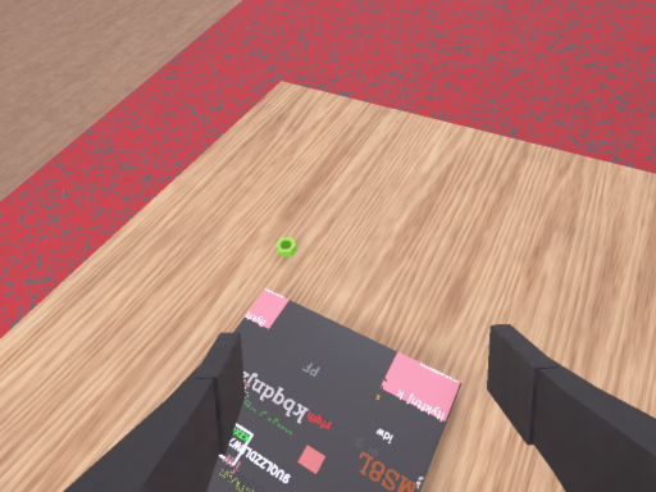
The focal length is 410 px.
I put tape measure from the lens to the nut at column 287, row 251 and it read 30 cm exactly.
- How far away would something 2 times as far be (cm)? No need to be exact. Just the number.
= 60
